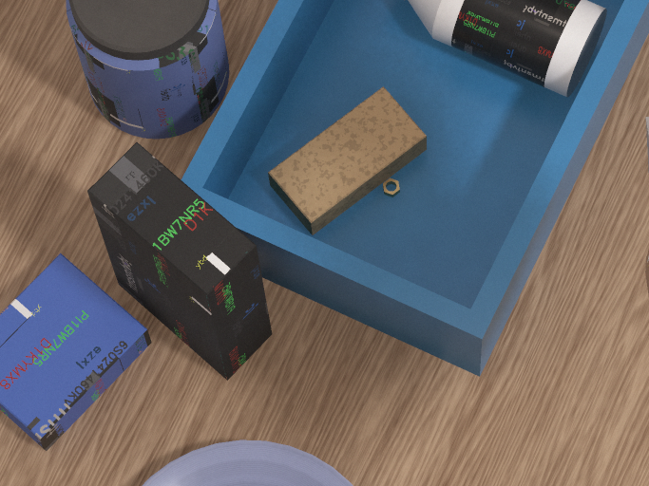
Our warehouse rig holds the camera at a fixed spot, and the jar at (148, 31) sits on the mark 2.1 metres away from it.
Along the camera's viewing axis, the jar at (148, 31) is 2.1 metres out.
